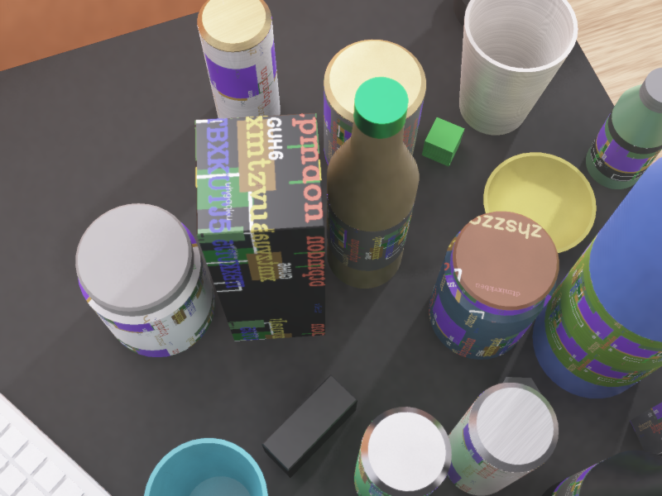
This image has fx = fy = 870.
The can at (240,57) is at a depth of 0.616 metres.
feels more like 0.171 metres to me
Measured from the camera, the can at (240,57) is 0.616 metres away.
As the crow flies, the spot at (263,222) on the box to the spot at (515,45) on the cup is 0.34 metres.
